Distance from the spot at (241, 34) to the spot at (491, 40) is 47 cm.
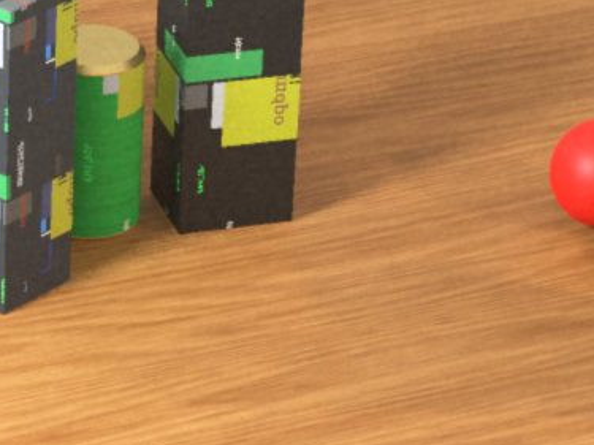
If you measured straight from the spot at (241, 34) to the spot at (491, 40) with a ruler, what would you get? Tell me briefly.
The straight-line distance between the spot at (241, 34) and the spot at (491, 40) is 47 cm.
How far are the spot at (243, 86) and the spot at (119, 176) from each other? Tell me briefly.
The 3D distance between the spot at (243, 86) and the spot at (119, 176) comes to 12 cm.
